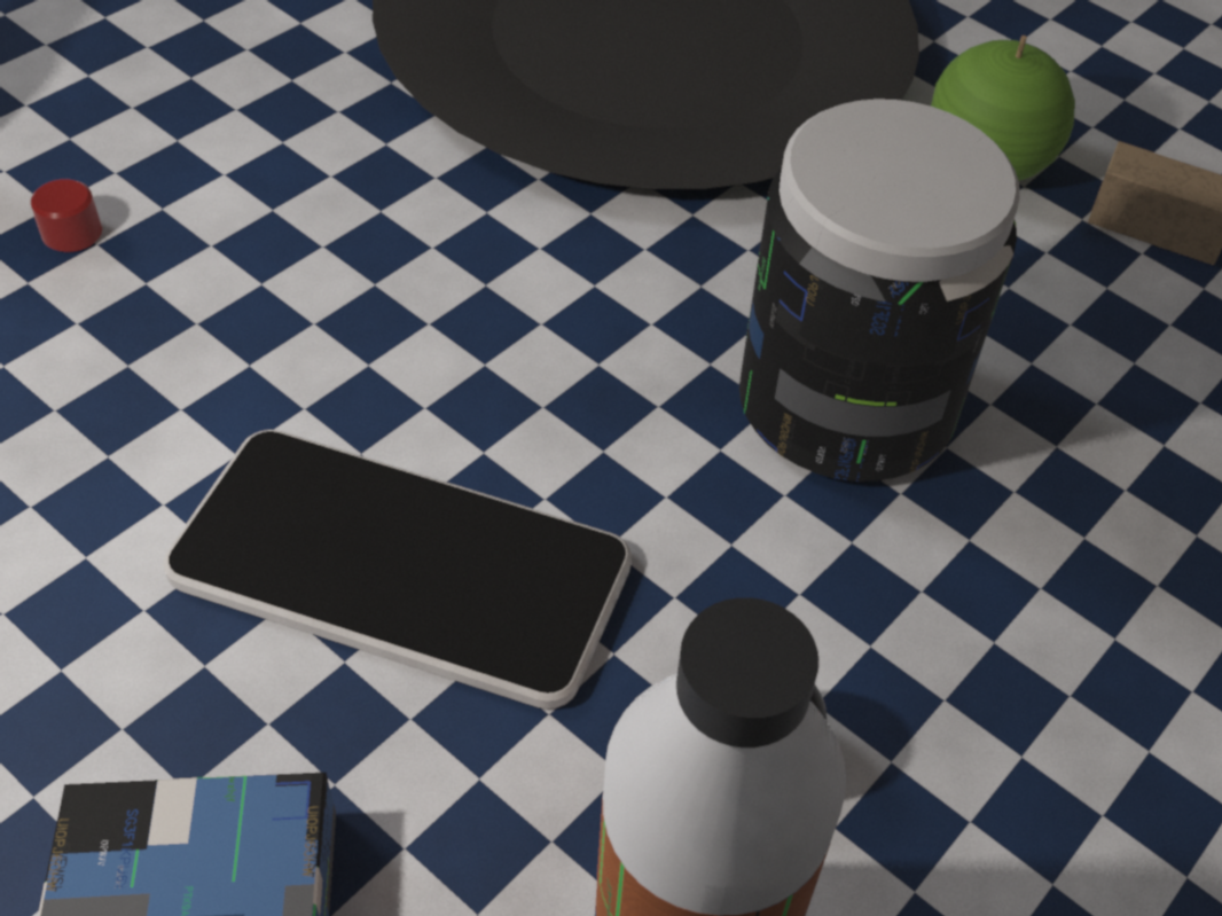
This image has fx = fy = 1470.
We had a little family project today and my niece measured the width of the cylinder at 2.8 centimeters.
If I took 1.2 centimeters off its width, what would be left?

1.6 centimeters

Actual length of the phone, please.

~18.2 centimeters

